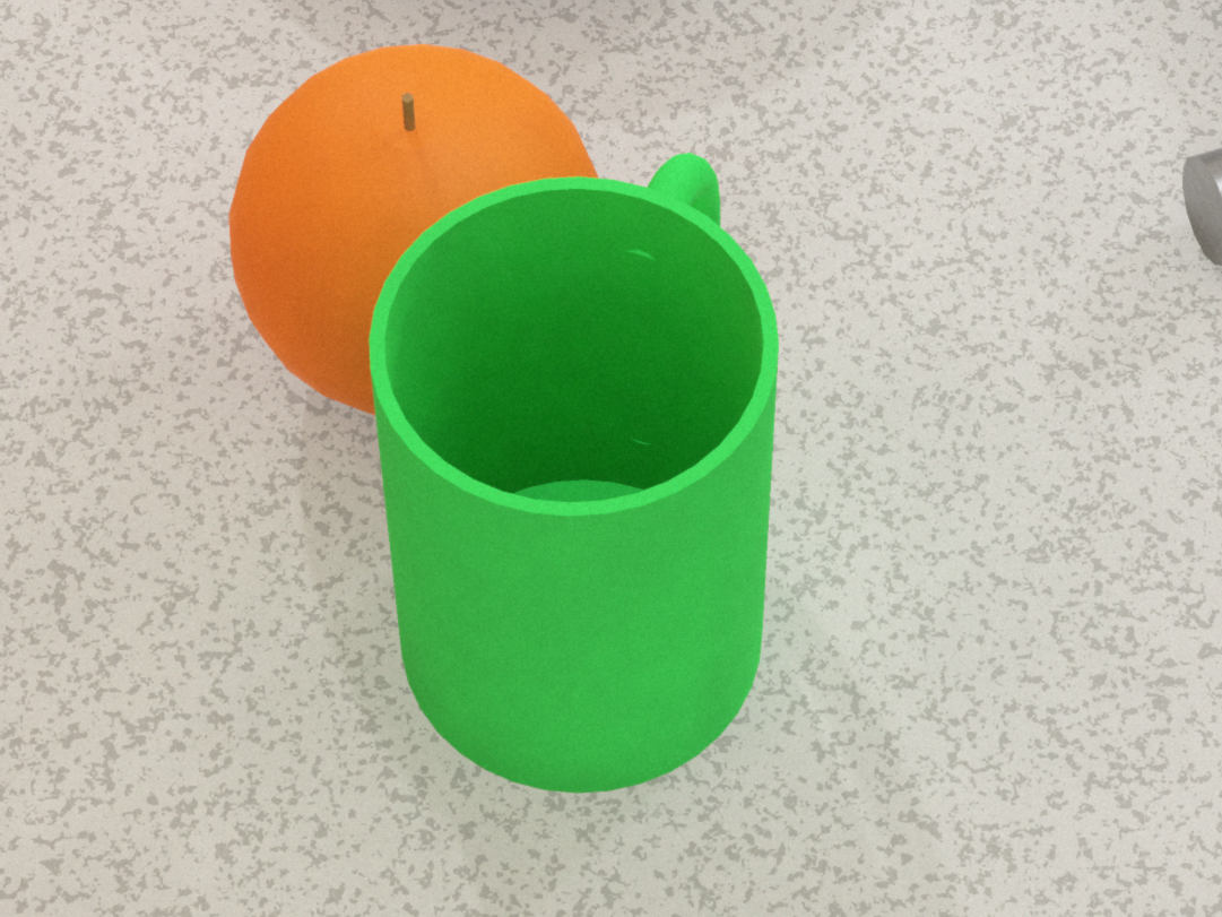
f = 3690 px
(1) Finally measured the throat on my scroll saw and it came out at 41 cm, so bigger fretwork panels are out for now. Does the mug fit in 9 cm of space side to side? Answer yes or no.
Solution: yes
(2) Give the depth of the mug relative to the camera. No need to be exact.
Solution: The camera is 80 cm from the mug.
